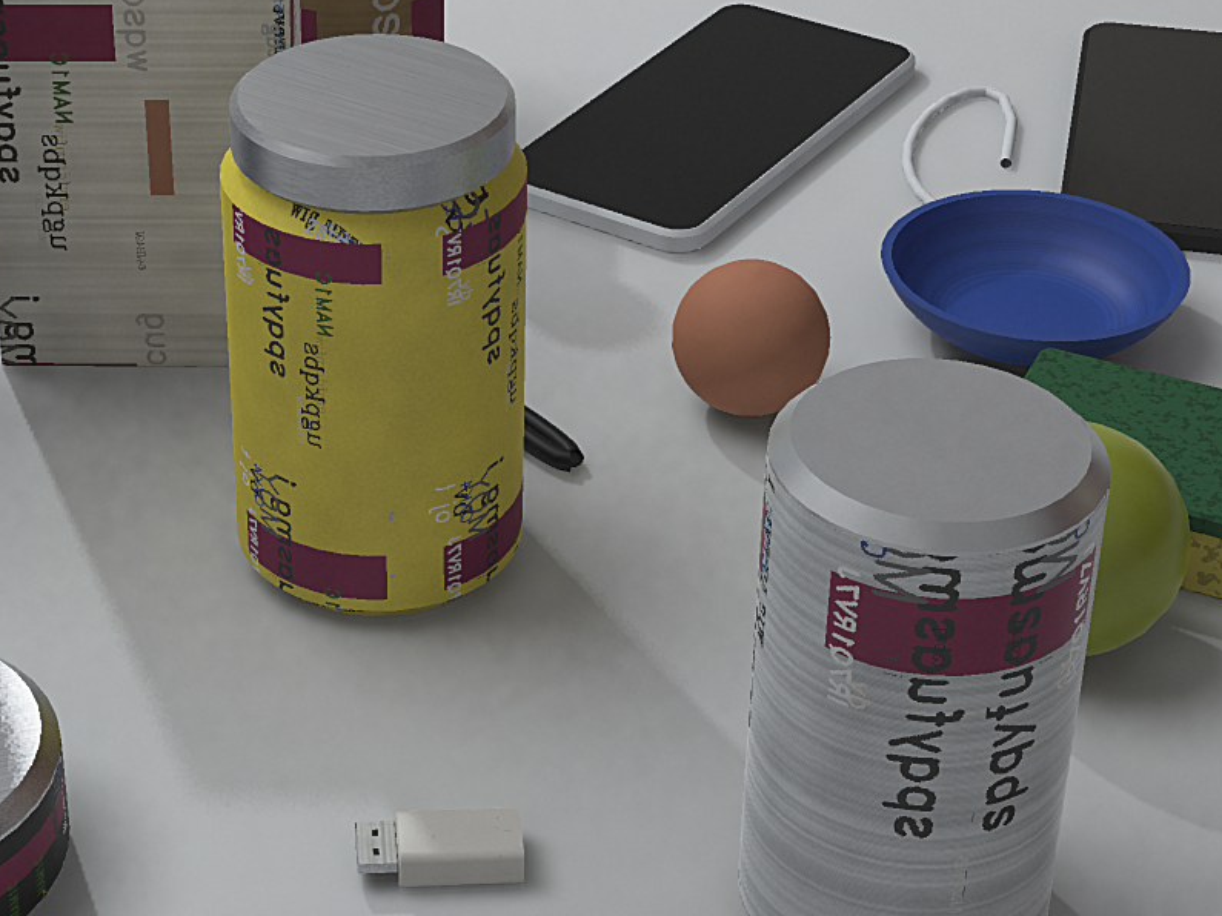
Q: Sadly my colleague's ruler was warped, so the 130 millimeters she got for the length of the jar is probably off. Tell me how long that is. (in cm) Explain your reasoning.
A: Depth: about 70.7 cm
Endpoints: (373, 34), (373, 615)
Size in pixels = 615 - 34 = 581 px
Focal length: about 2890 px
Physical size = depth * size in pixels / focal length = 70.7 * 581 / 2890 = 14.2 cm
